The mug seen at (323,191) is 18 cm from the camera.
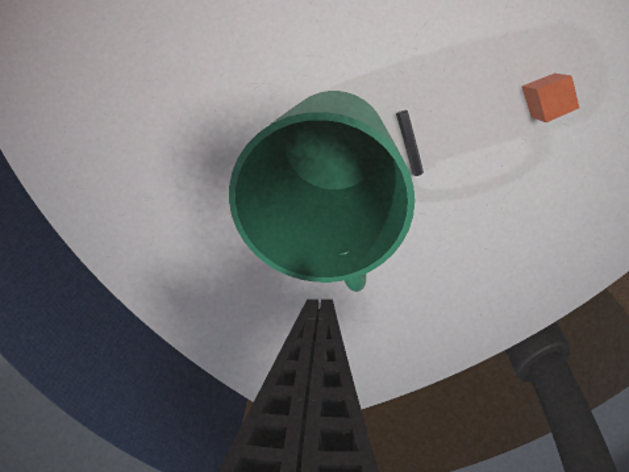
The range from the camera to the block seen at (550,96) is 12 cm.
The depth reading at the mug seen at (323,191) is 18 cm.
